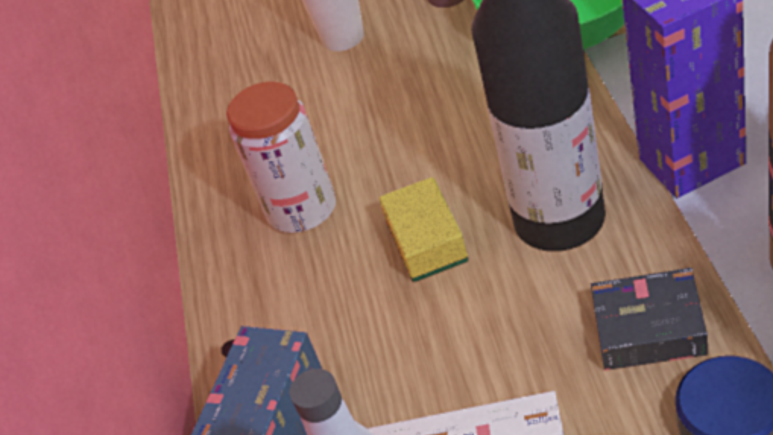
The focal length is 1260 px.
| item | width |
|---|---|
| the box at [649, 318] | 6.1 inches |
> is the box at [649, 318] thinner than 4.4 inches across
Nope.
